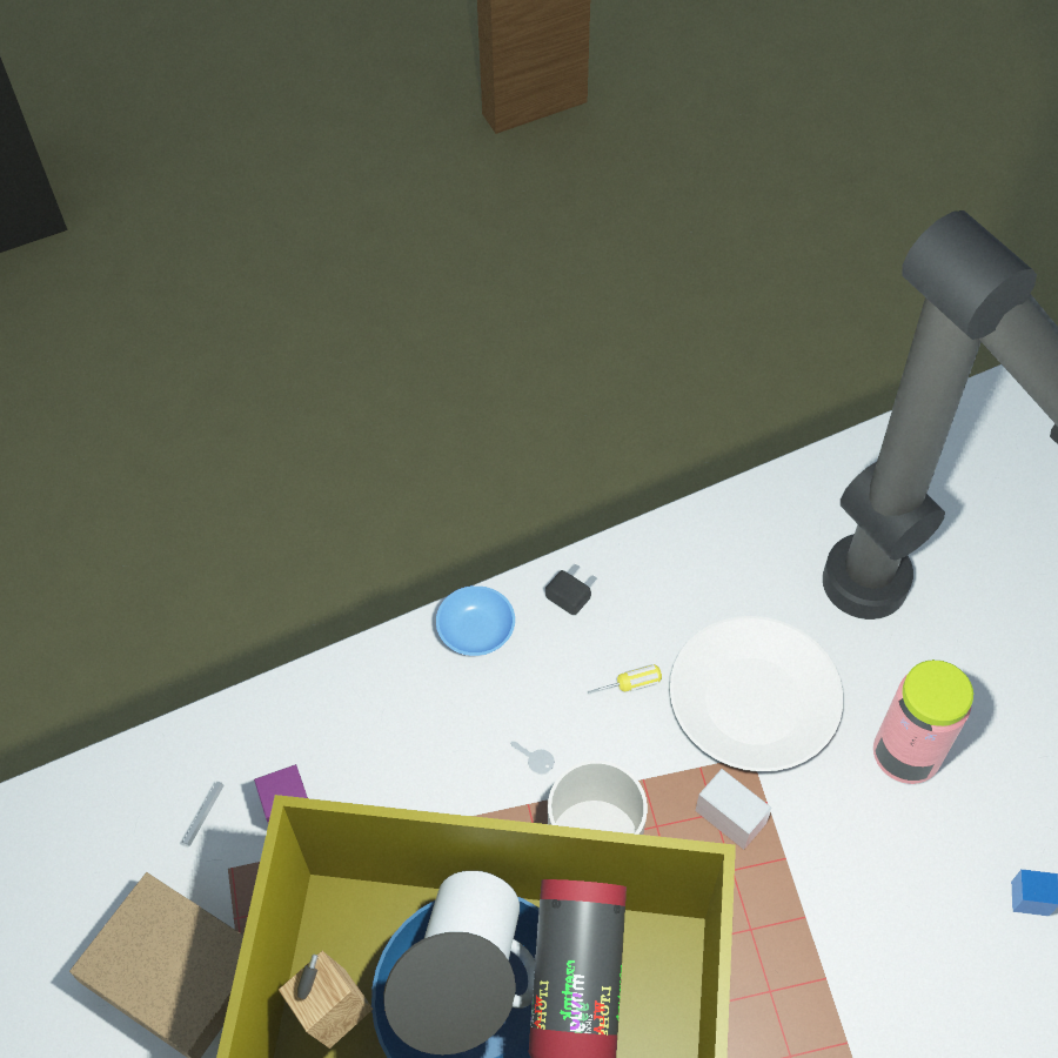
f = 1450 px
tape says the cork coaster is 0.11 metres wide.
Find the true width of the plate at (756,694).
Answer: 0.17 metres or so.
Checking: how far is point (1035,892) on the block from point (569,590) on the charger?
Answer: Around 0.52 metres.
